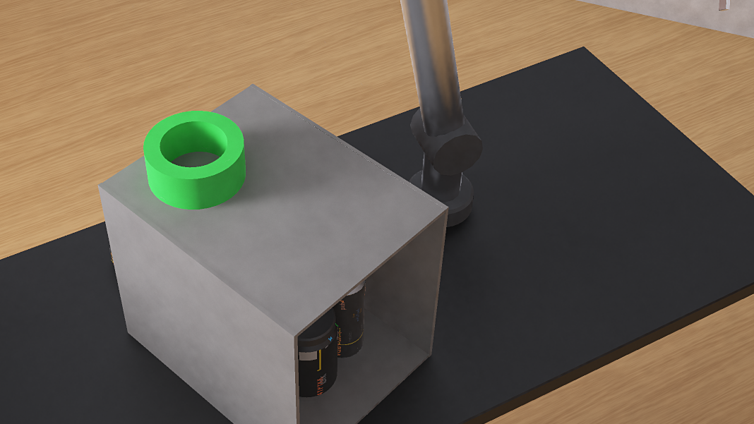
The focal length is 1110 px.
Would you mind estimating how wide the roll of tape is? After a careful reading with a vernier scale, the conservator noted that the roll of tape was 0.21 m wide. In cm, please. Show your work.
Physical span = 21.0 cm, as given
Answer: 21.0 cm
